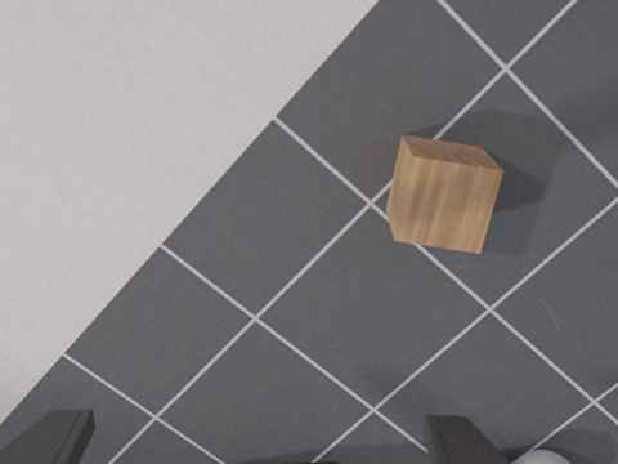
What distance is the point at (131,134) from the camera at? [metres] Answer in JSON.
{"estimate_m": 0.197}

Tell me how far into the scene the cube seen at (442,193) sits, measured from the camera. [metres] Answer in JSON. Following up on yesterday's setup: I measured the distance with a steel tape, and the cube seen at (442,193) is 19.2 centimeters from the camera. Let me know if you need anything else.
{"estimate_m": 0.192}

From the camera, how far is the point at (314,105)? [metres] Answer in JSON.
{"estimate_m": 0.21}

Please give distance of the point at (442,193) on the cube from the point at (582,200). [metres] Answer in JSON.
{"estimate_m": 0.063}

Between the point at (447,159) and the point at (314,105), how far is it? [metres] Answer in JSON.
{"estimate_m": 0.049}

